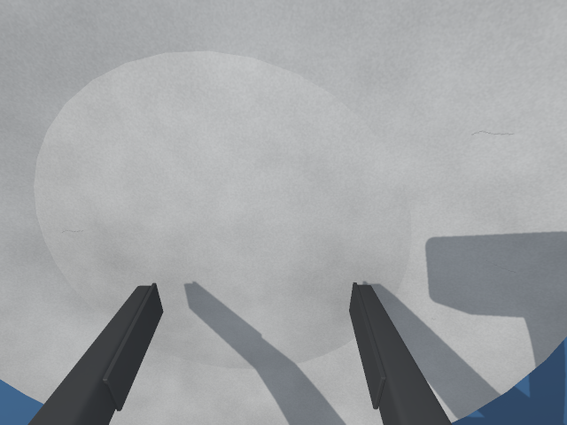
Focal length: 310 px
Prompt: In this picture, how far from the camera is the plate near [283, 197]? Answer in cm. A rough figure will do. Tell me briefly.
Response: I'd say 11 centimeters.

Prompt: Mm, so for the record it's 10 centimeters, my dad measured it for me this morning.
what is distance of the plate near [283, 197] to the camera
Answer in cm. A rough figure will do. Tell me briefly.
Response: It's 10 centimeters.

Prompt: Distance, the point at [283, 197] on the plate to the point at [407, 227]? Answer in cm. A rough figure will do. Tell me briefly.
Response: 4 centimeters

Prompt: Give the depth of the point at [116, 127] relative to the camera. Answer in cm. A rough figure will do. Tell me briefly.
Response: 9 centimeters from the camera.

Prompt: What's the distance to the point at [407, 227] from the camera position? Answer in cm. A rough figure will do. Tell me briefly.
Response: Depth: 10 centimeters.

